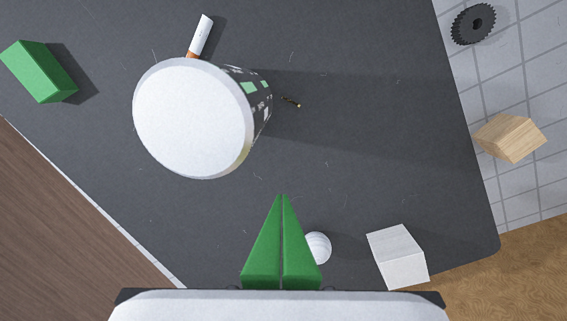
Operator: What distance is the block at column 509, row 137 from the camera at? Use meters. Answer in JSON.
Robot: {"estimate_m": 0.191}
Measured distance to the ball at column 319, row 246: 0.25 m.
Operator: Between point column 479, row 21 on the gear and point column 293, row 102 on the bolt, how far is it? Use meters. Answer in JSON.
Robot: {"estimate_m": 0.178}
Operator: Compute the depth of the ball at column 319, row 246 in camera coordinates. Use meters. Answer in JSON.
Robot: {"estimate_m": 0.25}
